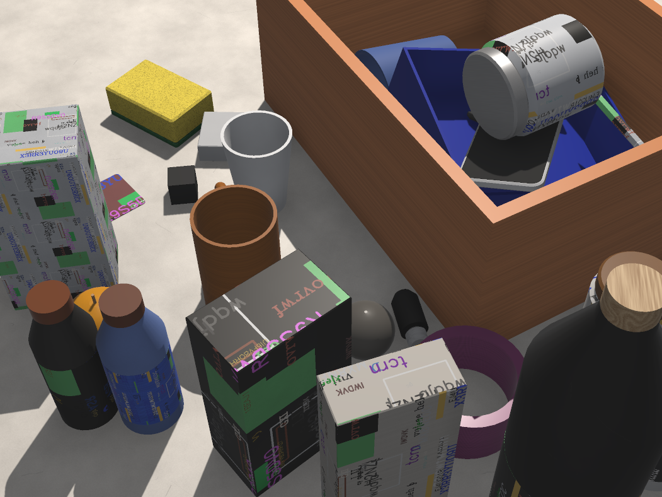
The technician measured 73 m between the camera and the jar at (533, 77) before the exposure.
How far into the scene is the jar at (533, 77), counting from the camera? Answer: It looks closer to 73.2cm, so I'd double-check that 73 m.
